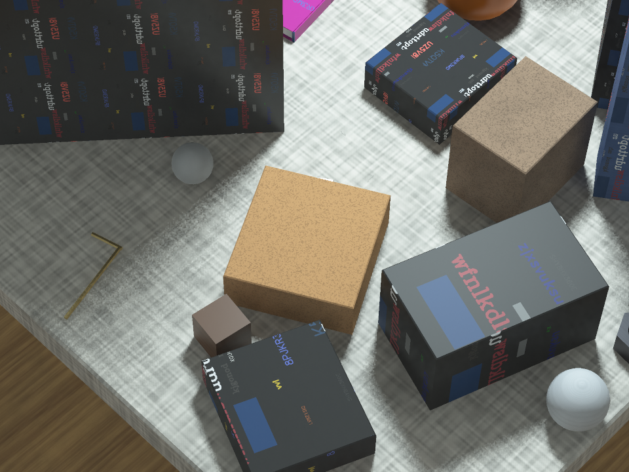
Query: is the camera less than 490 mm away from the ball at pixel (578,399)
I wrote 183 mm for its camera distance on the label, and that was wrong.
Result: no
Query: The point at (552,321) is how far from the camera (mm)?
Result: 1124 mm
